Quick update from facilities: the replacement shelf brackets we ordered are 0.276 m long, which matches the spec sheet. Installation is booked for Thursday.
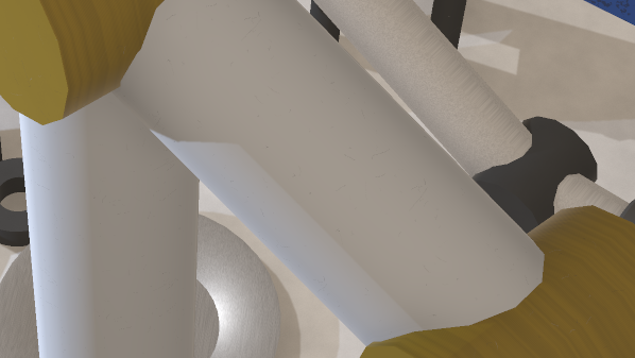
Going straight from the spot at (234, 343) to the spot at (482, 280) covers 0.62 m.
